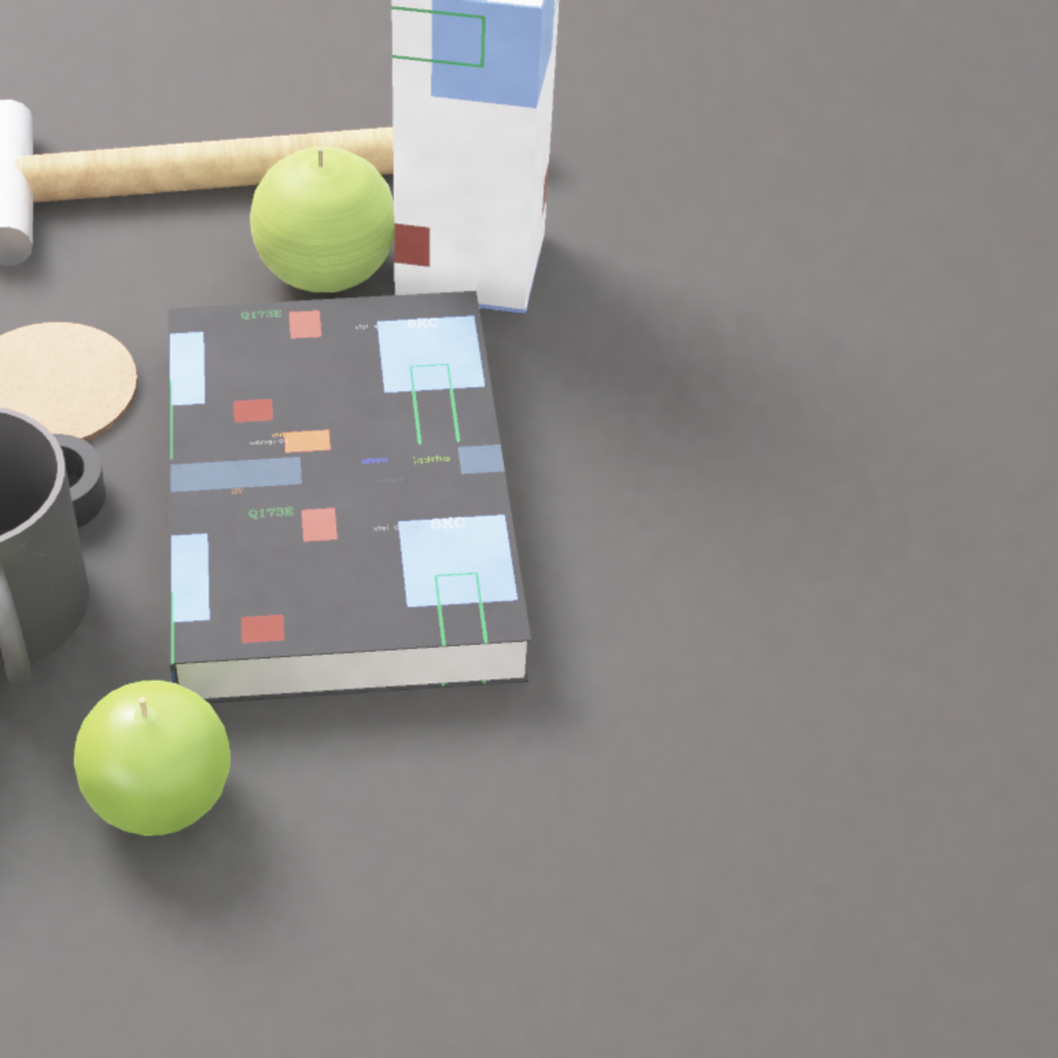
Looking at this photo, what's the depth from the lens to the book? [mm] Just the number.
892
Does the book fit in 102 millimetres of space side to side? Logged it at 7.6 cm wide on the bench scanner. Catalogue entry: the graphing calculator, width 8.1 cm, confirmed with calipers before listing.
yes
